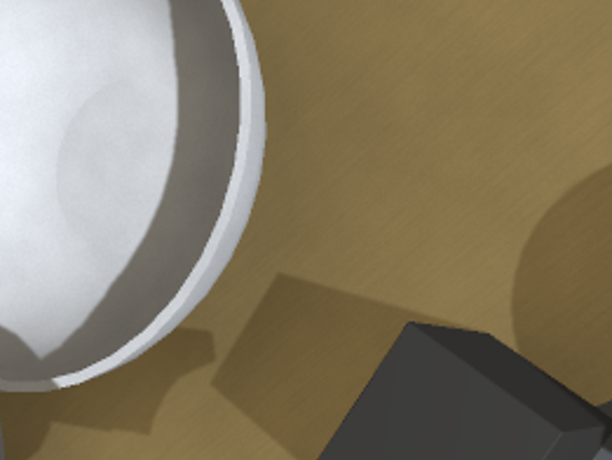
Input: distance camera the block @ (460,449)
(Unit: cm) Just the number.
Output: 20.6
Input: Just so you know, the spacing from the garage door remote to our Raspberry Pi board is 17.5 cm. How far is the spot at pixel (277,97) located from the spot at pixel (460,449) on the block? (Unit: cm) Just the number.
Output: 13.5
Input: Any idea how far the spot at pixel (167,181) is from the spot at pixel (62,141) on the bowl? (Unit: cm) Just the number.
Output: 4.7
